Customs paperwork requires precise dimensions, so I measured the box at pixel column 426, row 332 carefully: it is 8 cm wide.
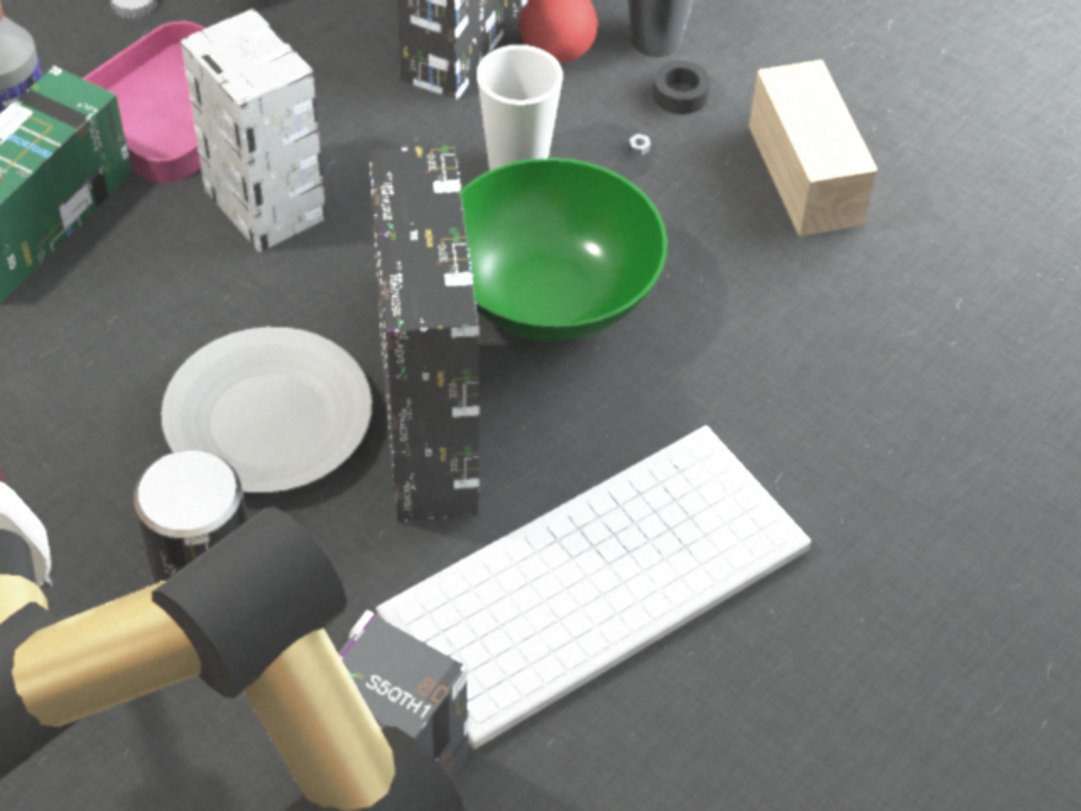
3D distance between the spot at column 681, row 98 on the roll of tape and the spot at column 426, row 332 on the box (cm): 67
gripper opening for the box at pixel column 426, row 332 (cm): 8
